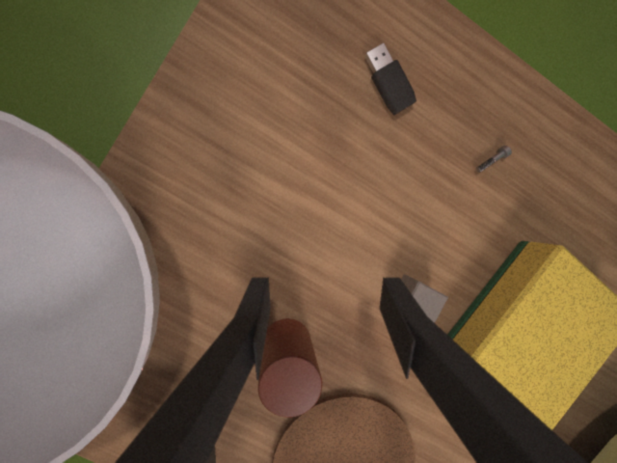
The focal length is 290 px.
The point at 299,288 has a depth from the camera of 18.3 cm.
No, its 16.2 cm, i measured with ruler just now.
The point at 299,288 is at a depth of 16.2 cm.
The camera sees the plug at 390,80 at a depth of 15.2 cm.
